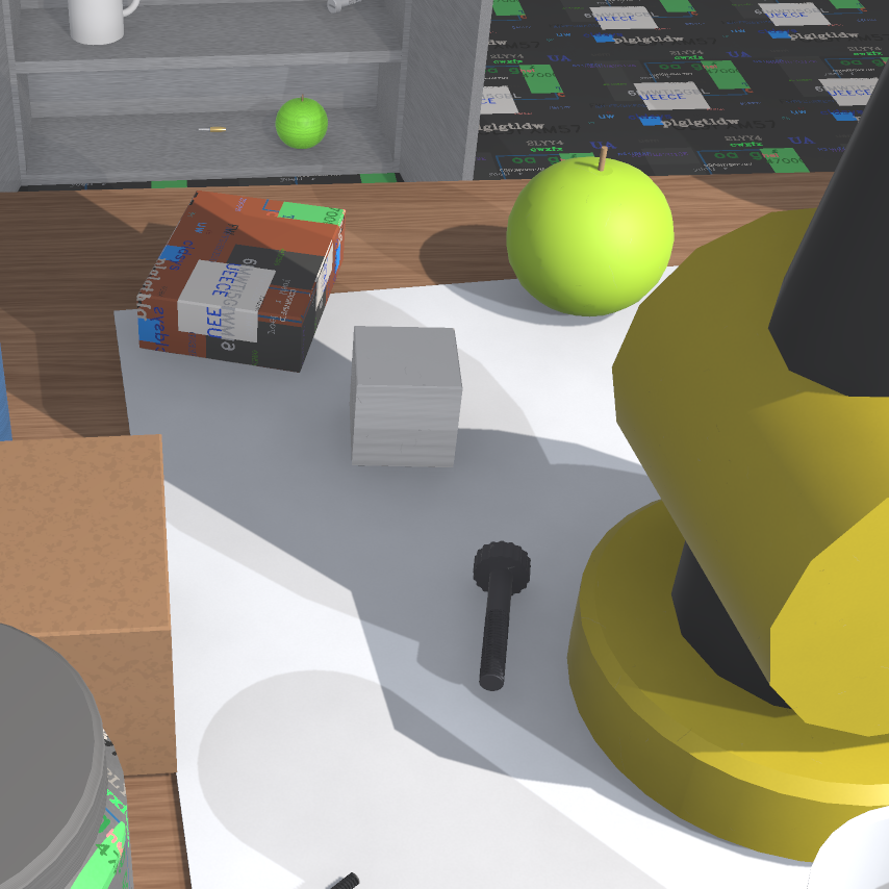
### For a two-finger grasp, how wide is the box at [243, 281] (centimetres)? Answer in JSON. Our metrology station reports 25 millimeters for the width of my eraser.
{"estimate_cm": 7.6}

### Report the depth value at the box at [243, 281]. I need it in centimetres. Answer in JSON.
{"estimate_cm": 60.8}

